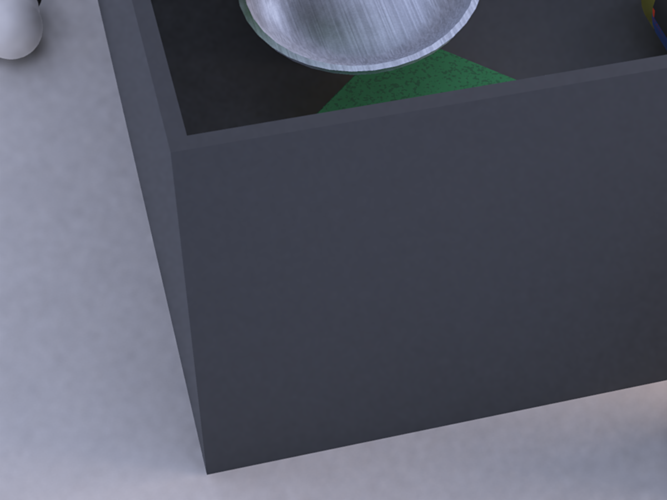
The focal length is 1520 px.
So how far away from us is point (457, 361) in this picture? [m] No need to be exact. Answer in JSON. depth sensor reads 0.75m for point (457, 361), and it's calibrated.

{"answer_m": 0.75}

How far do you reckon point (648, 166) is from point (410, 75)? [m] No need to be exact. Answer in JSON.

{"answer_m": 0.25}

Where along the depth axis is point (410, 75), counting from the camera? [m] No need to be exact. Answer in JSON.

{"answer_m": 0.9}

